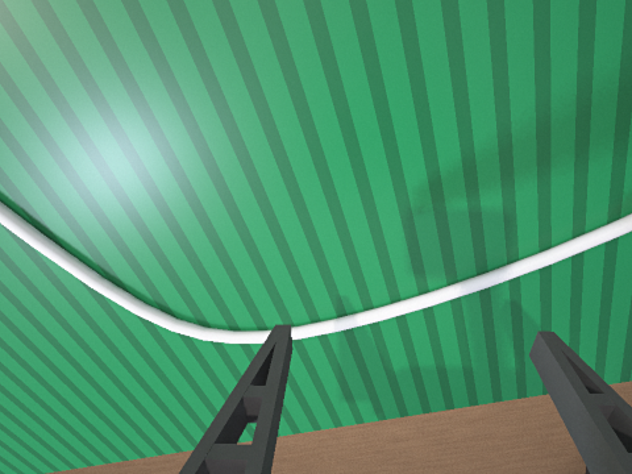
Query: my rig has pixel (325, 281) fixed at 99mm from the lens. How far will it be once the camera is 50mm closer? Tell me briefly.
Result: Going by the figure you gave, it's 49mm.
